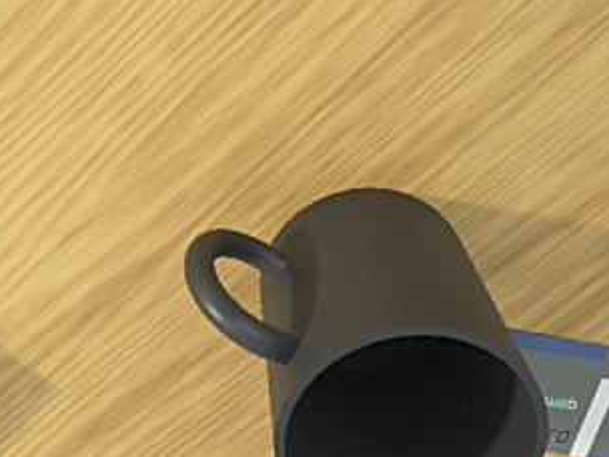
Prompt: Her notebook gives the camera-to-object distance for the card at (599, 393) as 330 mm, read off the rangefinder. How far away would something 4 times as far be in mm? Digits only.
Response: 1320

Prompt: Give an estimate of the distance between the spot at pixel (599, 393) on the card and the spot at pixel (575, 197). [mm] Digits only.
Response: 72

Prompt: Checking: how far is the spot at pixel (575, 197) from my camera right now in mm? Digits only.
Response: 300

